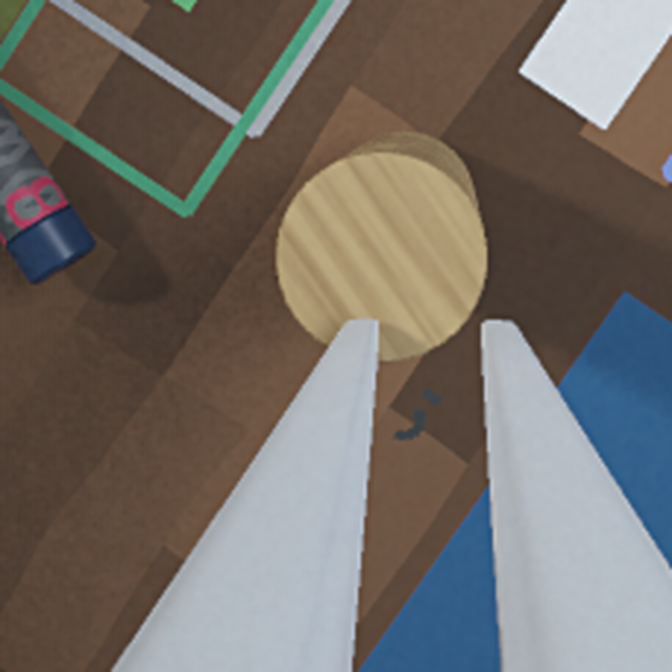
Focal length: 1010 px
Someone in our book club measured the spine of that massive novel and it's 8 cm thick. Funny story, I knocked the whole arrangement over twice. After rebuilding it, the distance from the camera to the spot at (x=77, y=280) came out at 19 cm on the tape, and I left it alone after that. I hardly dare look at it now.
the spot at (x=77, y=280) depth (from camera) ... 19 cm.
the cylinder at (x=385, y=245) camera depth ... 12 cm.
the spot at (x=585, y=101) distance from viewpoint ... 17 cm.
